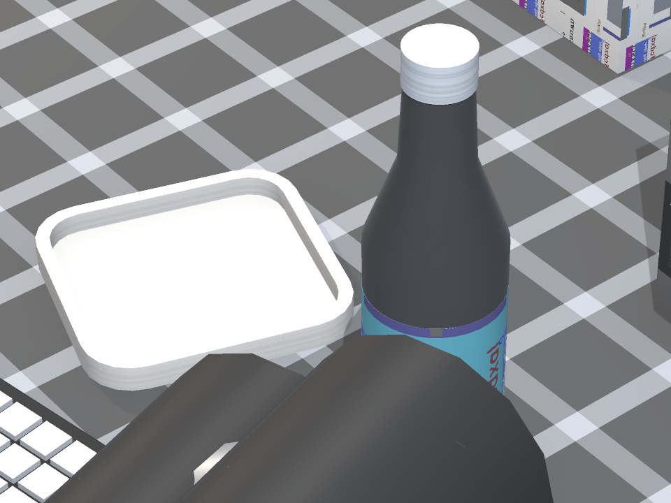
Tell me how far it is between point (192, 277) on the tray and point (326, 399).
48 cm
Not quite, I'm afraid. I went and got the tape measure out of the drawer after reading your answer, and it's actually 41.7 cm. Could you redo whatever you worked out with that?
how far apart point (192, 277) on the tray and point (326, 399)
41.7 cm
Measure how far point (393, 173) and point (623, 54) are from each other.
32.6 cm
